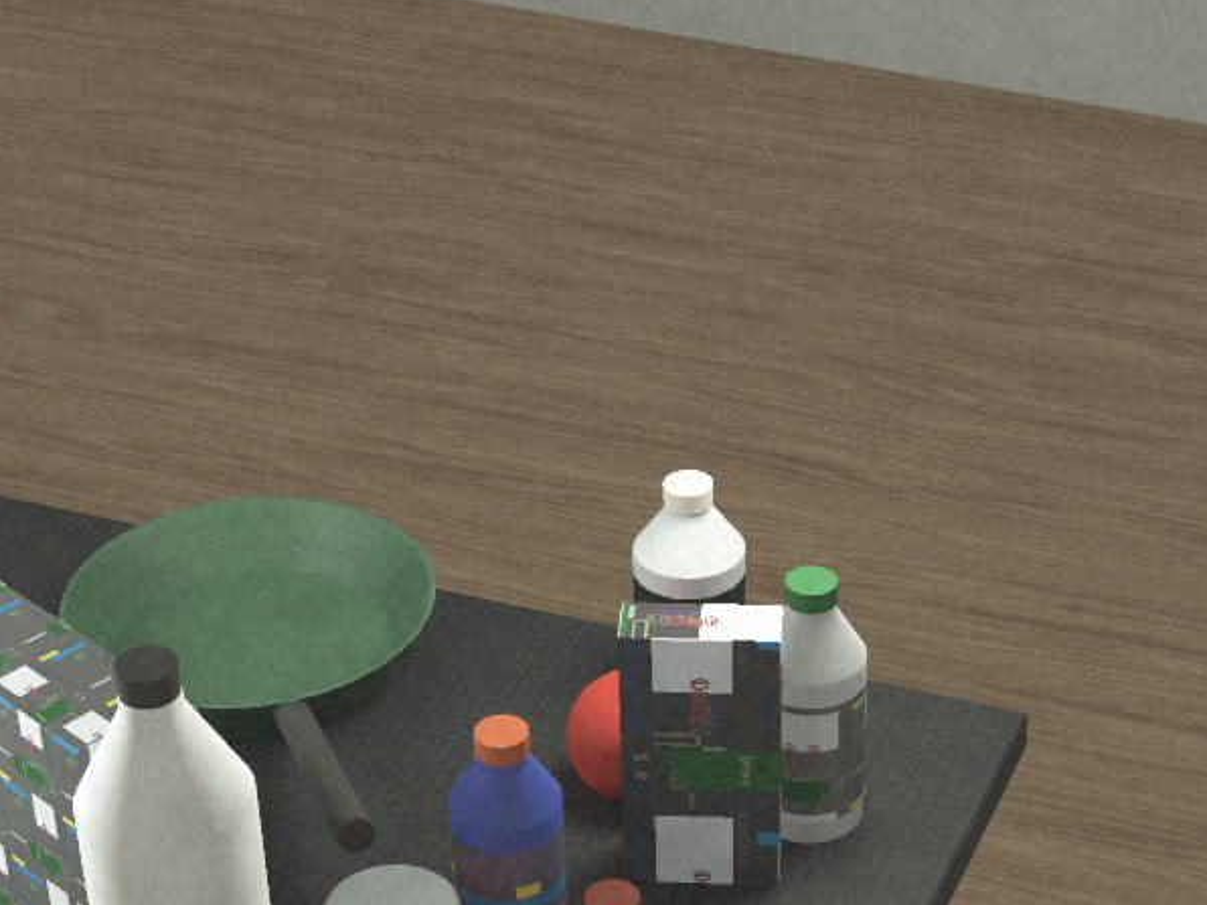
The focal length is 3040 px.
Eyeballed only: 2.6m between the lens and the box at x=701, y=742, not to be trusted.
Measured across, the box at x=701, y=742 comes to 0.09m.
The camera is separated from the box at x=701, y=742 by 1.7m.
